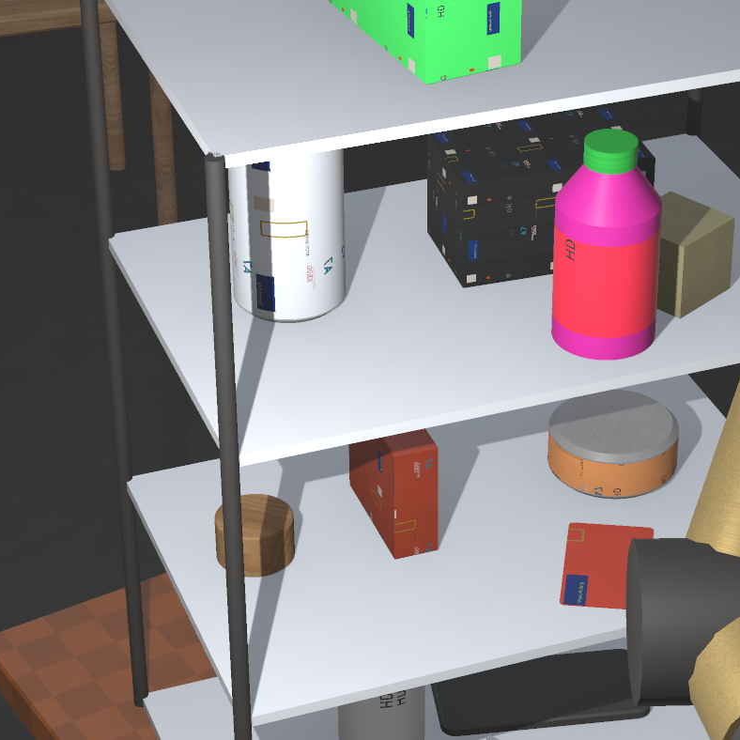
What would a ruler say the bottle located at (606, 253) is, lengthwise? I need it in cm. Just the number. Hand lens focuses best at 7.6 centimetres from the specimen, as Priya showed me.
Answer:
13
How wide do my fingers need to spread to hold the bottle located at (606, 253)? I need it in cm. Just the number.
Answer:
6
